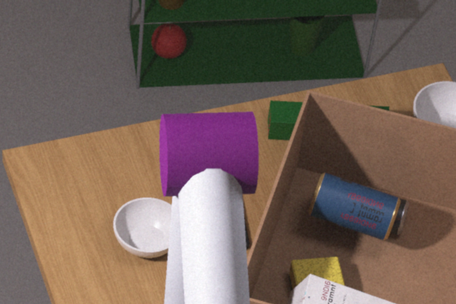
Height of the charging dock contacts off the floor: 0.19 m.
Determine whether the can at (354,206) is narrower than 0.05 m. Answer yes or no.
no
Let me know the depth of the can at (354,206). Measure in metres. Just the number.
2.79
